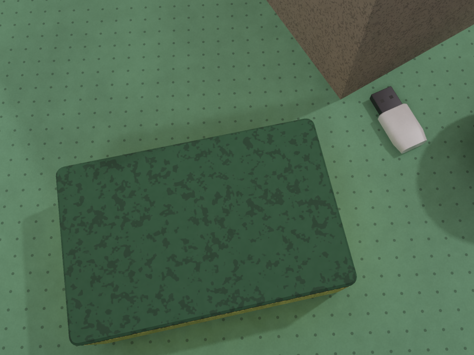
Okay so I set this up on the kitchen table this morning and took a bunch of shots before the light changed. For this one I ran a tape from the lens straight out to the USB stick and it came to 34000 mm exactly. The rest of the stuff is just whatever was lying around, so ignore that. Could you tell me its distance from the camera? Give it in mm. About 237 mm, going by the photo. Is 34000 mm a typo?
